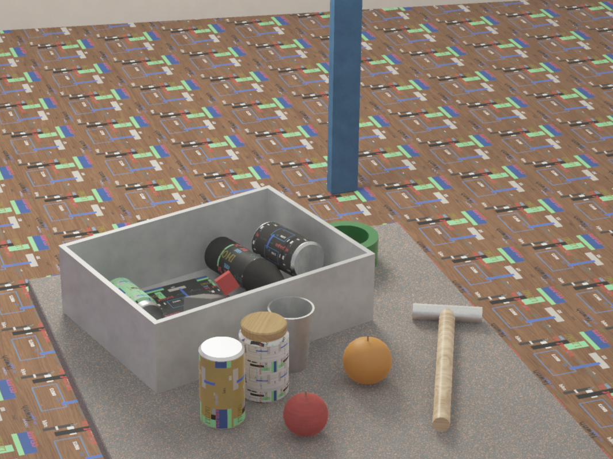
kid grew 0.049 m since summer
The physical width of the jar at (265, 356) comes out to 0.06 m.
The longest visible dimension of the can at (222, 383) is 0.13 m.
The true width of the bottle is 0.05 m.
